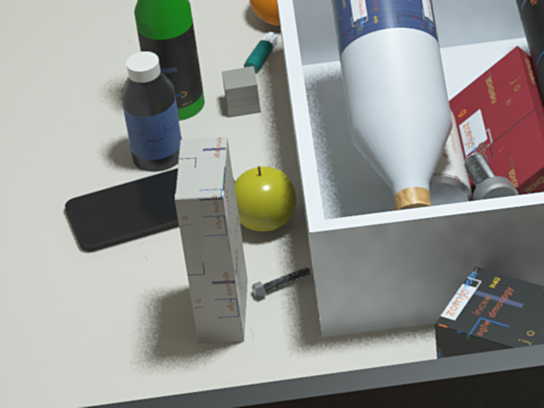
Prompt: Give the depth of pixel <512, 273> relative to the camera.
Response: approximately 1.93 m

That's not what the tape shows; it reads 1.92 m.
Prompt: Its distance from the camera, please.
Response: 1.92 m

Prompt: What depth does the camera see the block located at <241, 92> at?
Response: approximately 2.18 m

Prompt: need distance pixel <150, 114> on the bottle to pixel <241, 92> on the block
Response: approximately 0.12 m

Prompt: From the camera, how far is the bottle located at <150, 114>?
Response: approximately 2.1 m

